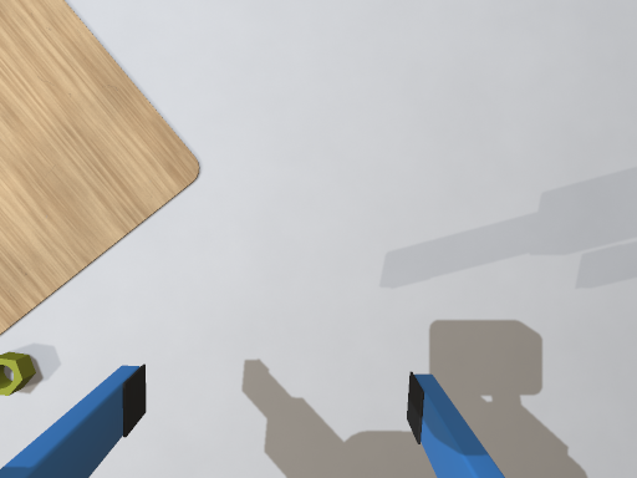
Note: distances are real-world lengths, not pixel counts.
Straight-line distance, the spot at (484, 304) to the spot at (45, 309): 26.2 cm.
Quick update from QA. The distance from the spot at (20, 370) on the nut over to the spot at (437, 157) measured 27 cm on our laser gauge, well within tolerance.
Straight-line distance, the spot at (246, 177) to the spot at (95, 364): 14 cm.
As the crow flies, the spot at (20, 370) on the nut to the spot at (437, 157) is 27 cm.
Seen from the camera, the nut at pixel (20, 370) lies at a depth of 18.8 cm.
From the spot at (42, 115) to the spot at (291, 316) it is 18.6 cm.
